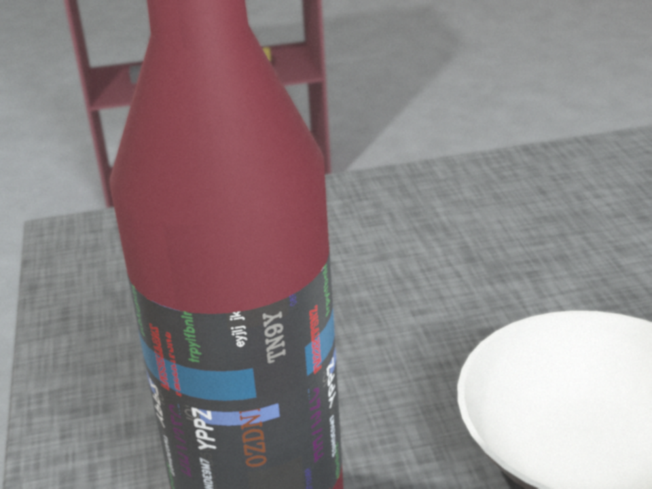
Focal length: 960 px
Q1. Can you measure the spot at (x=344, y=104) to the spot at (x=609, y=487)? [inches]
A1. 85.8 inches

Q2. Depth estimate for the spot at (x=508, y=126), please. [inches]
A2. 94.8 inches

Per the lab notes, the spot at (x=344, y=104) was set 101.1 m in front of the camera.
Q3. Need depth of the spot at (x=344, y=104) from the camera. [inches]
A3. It looks closer to 101.1 inches, so I'd double-check that 101.1 m.

